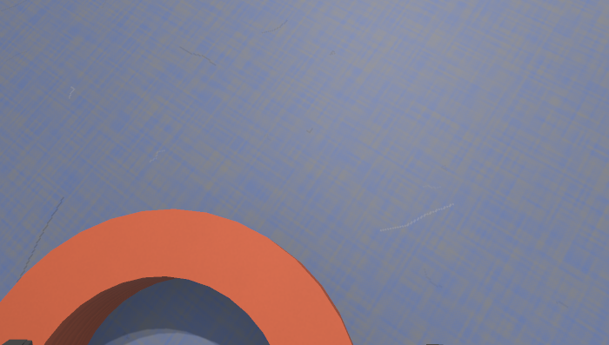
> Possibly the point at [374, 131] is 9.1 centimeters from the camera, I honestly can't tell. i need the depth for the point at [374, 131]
14.3 centimeters
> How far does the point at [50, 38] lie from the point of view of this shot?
16.6 centimeters
